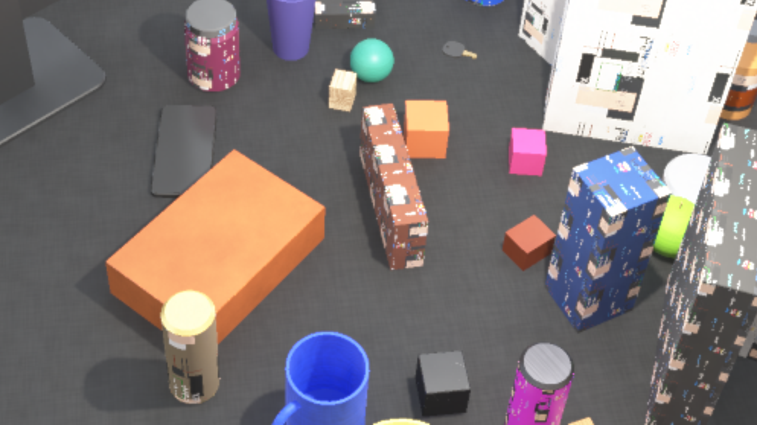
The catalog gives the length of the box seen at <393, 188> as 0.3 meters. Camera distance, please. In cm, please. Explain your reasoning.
Real span = 30.0 cm (from the question)
Endpoints: (372, 106), (414, 265)
Span in pixels = √((414 − 372)² + (265 − 106)²) = 164 px
Focal length ≈ 1270 px
Distance = focal length × real span ÷ span in pixels = 1270 × 30.0 ÷ 164 = 232.3 cm
